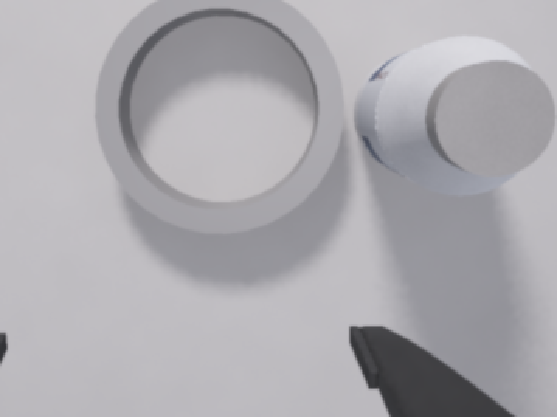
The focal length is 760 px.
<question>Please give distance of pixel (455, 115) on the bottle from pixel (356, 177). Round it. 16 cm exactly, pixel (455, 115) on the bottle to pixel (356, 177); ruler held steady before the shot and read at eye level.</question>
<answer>16 cm.</answer>
